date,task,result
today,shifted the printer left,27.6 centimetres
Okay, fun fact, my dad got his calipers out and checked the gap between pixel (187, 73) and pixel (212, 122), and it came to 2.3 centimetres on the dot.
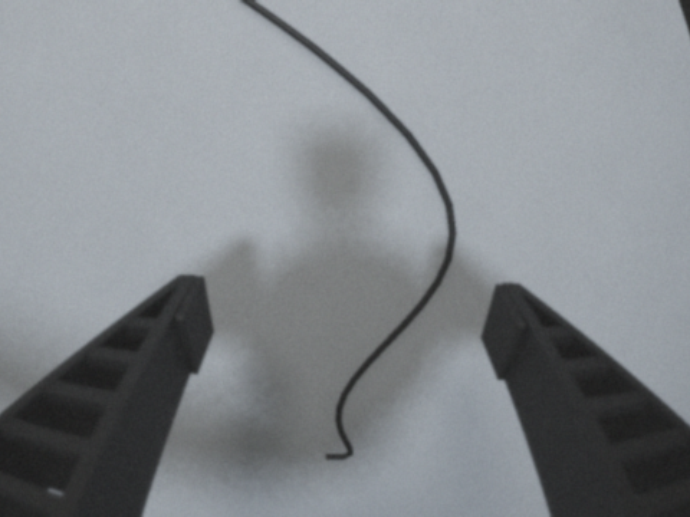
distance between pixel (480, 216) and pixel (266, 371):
11.9 centimetres.
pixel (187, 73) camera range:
13.8 centimetres.
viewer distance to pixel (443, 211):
16.3 centimetres.
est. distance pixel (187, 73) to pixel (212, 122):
2.3 centimetres.
